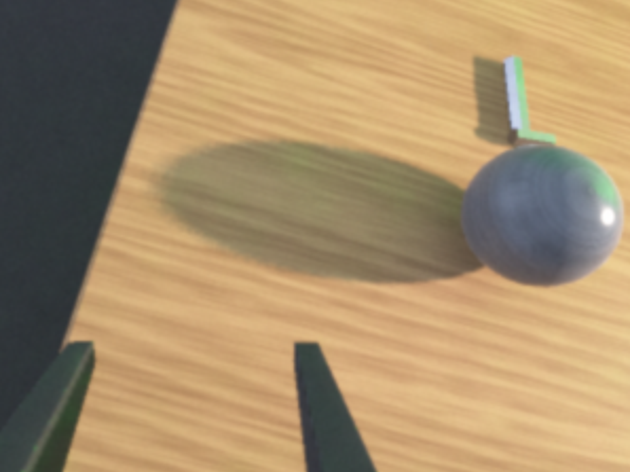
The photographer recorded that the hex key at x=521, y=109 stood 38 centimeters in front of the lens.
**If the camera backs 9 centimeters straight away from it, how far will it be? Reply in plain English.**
That would be 47 centimeters.

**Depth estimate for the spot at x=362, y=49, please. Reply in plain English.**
Depth: 36.8 centimeters.

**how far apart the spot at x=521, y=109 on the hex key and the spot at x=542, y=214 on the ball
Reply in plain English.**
12.1 centimeters

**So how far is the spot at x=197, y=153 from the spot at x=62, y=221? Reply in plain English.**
Straight line: 92.2 centimeters.

